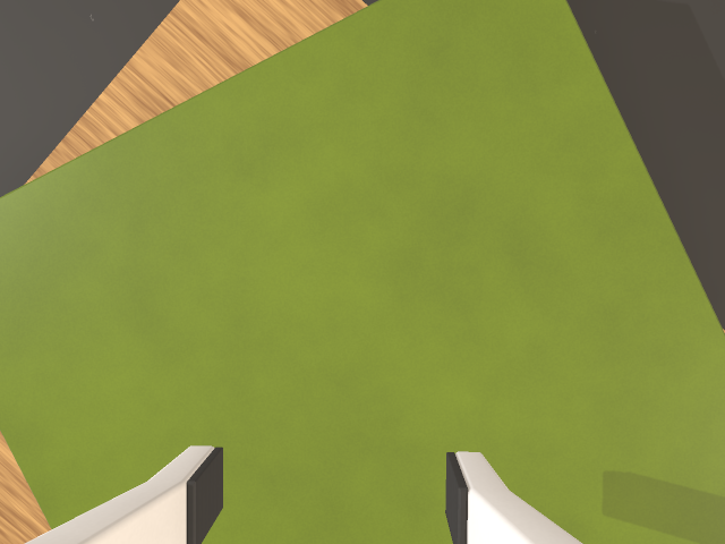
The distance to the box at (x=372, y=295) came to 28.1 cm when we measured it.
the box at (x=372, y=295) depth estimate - 28.1 cm.
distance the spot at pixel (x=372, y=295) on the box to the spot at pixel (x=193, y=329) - 8.7 cm.
